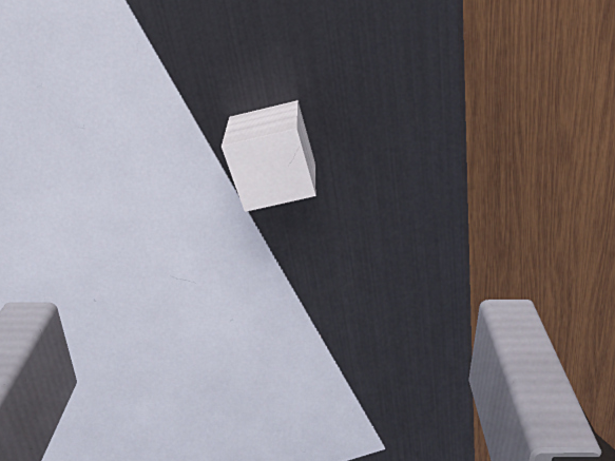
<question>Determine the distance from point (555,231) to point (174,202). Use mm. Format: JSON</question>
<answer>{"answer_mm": 875}</answer>
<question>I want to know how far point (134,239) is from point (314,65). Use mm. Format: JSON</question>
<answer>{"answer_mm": 81}</answer>
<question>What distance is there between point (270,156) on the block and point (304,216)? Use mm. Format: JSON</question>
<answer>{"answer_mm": 38}</answer>
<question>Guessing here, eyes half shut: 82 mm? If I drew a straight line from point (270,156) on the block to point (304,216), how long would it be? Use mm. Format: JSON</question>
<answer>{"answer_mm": 38}</answer>
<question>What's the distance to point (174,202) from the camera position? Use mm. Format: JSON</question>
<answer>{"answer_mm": 202}</answer>
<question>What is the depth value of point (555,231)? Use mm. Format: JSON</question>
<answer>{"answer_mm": 971}</answer>
